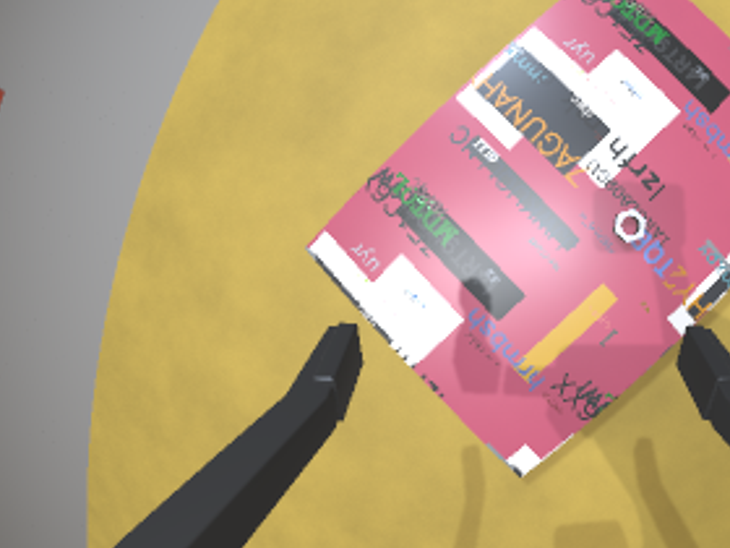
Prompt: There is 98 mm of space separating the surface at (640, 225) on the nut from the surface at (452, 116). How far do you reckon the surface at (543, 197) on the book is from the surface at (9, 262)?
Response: 1854 mm

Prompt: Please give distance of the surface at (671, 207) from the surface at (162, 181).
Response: 311 mm

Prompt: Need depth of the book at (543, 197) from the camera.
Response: 195 mm

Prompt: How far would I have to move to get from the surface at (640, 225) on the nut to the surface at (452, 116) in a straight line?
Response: 98 mm

